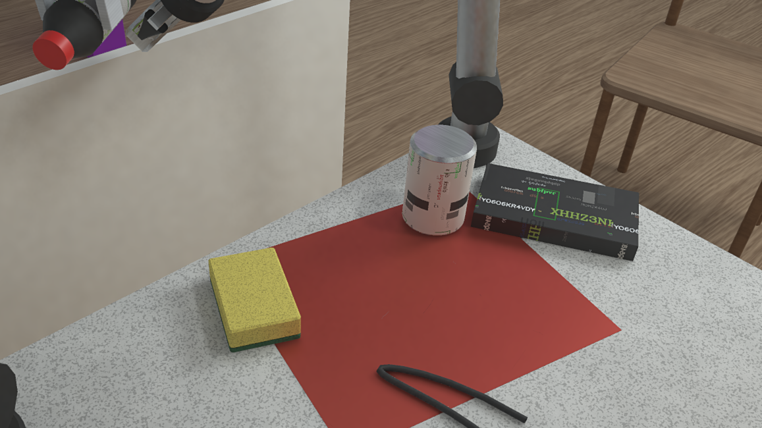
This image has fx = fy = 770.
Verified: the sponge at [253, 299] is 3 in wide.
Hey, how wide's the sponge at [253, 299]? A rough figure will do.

3 in

